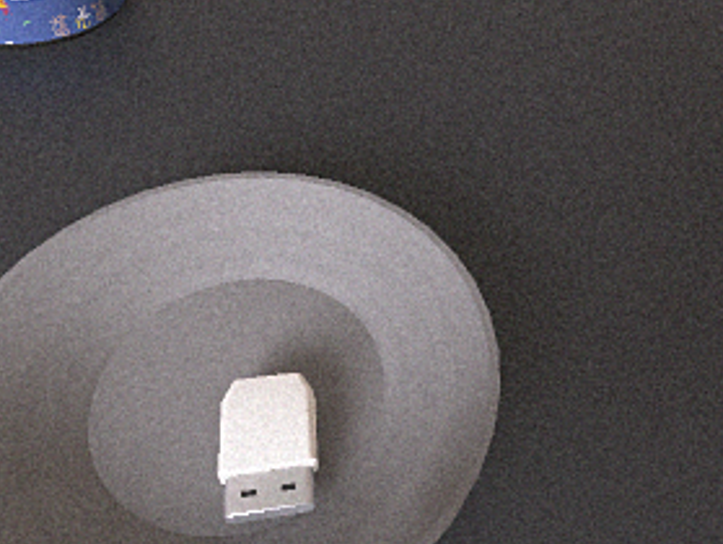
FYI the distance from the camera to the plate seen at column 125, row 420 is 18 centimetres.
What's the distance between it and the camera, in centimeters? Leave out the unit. 18
